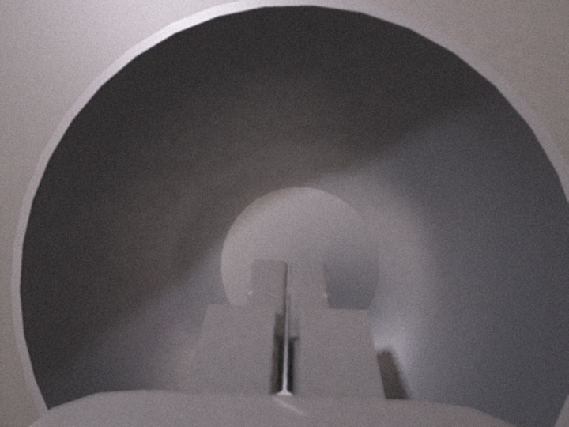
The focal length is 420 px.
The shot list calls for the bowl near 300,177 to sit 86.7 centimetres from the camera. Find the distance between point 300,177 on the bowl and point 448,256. 6.3 centimetres
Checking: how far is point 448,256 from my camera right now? 15.1 centimetres
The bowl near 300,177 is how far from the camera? 17 centimetres
